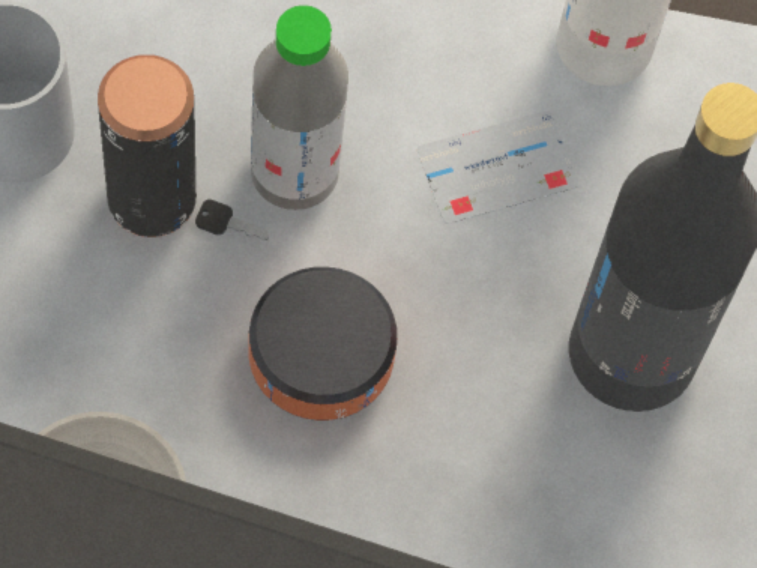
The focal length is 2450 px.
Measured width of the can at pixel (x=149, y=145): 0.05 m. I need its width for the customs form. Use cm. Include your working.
True size = 5.0 cm (given)
There's nothing to calculate: the width is 5.0 cm.
